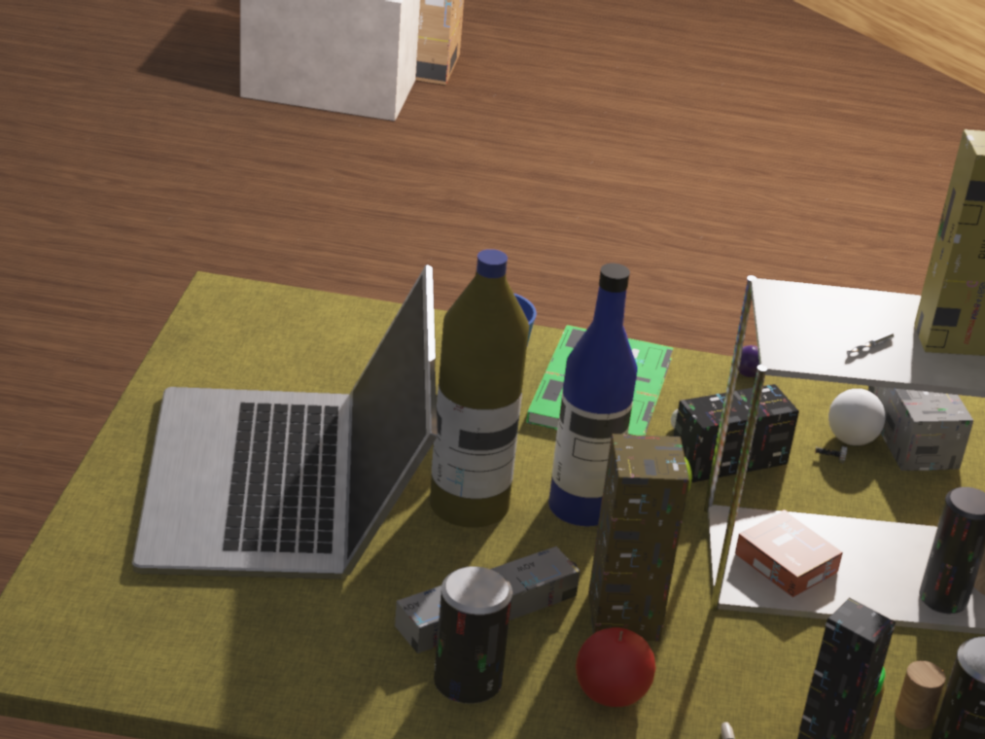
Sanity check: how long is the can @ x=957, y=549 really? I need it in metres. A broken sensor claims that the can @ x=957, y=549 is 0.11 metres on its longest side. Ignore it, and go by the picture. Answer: 0.14
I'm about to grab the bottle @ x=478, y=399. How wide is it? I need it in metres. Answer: 0.09
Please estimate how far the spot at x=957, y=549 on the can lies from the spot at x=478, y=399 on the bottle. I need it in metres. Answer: 0.51
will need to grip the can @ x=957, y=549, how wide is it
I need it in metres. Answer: 0.05
